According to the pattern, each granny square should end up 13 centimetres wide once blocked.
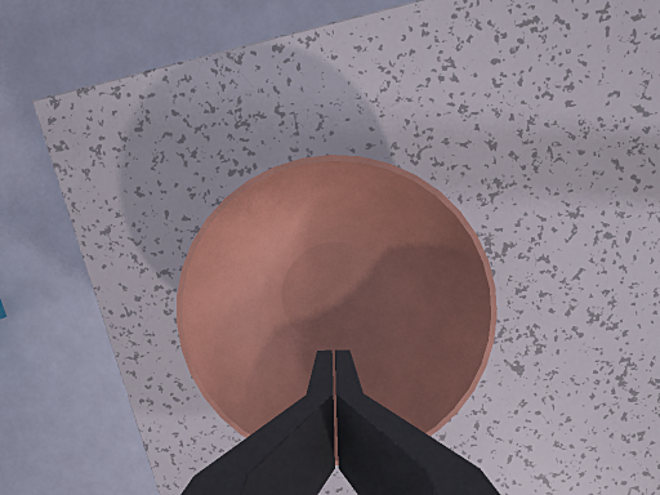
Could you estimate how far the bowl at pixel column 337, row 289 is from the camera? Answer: About 24.8 centimetres
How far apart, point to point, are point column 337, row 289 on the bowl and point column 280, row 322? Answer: About 4.3 centimetres
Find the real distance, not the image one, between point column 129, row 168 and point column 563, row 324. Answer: About 30.1 centimetres
